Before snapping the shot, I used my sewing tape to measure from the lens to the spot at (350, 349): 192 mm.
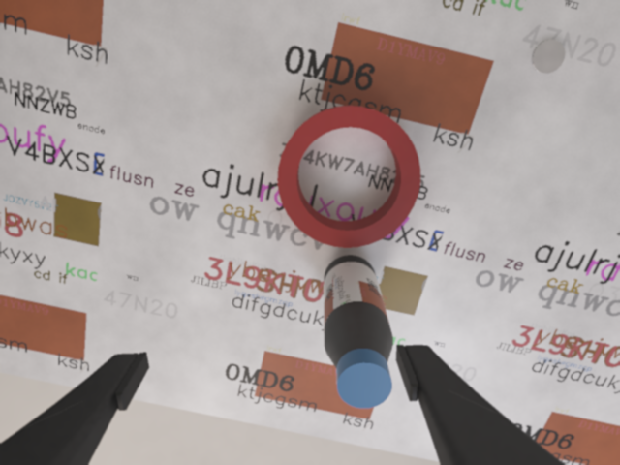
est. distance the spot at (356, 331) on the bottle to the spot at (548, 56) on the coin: 192 mm.
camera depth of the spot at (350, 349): 192 mm.
